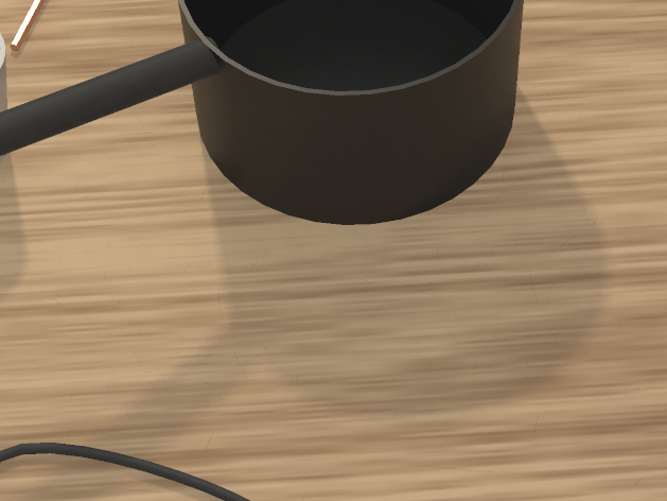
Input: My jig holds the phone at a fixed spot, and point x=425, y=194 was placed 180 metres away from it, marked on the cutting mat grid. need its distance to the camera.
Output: I think there's been a mix-up: it looks like 1.3 metres, not 180 metres.
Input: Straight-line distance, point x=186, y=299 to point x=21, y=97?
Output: Approximately 0.2 metres.
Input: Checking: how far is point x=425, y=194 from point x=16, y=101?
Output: Estimated: 0.3 metres.
